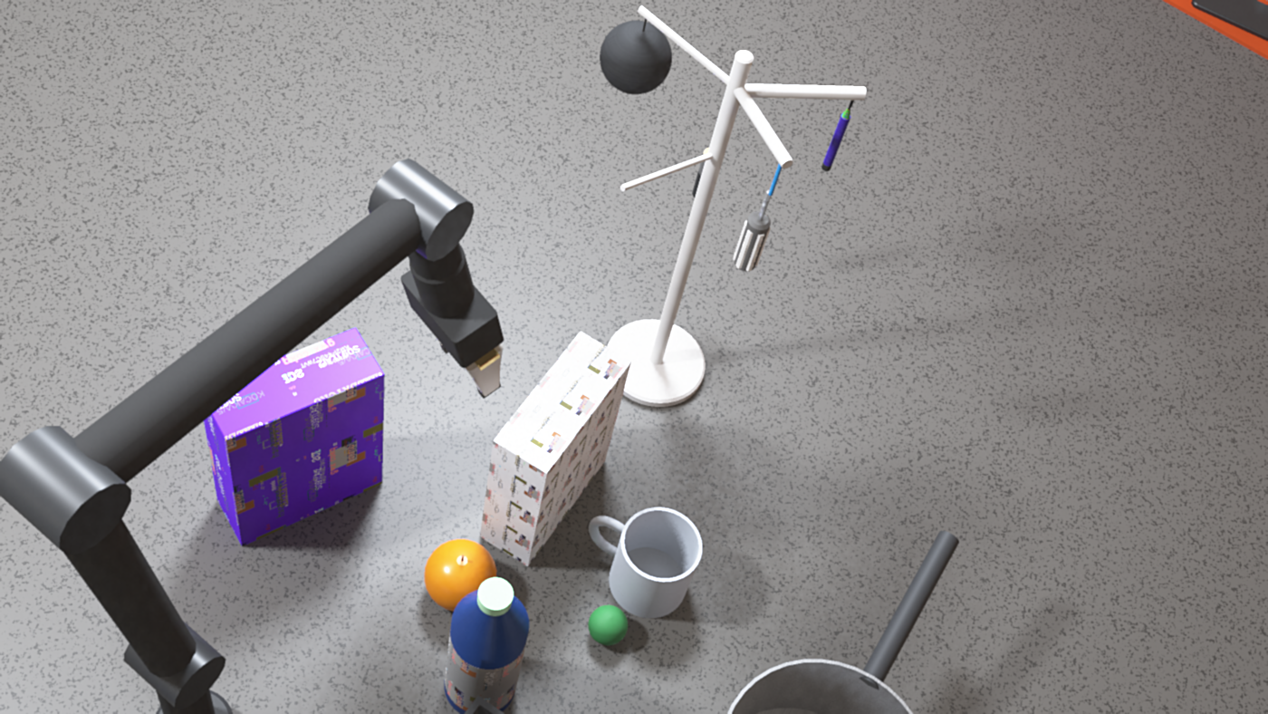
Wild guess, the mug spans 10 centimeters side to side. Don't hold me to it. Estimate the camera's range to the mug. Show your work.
Real span ≈ 9.7 cm
Edges: (609, 573), (700, 540)
Span in the image = √((700 - 609)² + (573 - 540)²) = 97 px
Focal length ≈ 1470 px
Distance from the camera = focal length × real span / span in the image = 1470 × 9.7 / 97 = 147.0 cm
